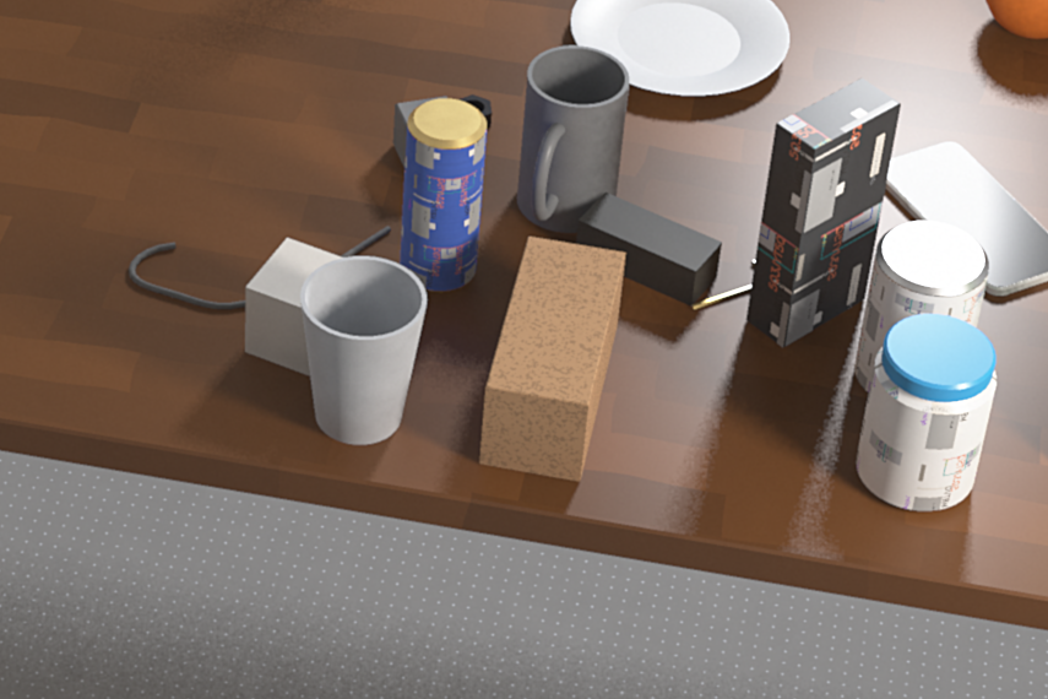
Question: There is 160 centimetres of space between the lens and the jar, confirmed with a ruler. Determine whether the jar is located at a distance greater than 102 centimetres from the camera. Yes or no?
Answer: Yes.

